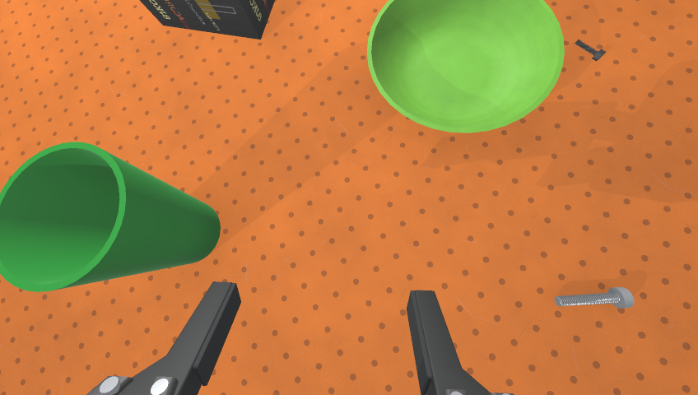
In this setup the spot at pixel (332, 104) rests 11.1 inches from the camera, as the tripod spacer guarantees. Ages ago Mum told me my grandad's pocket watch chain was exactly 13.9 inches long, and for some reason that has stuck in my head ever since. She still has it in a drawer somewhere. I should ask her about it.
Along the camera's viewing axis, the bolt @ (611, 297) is 8.2 inches out.
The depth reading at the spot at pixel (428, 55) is 10.9 inches.
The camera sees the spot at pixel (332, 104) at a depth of 11.1 inches.
